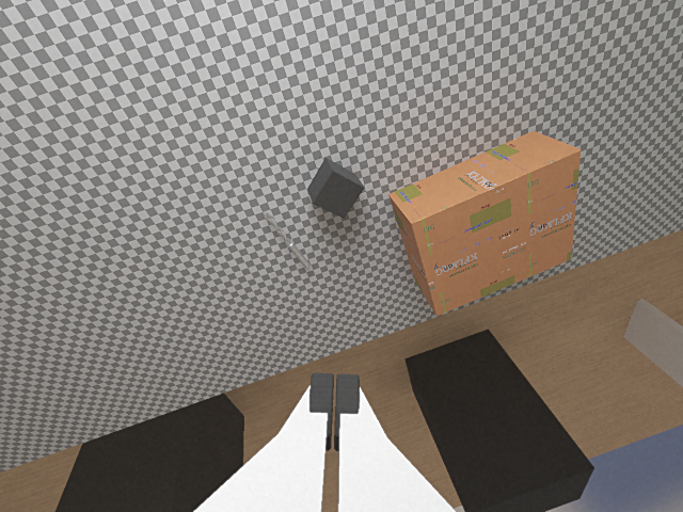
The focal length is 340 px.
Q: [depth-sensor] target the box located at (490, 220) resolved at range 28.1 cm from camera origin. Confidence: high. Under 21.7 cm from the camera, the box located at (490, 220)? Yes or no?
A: no
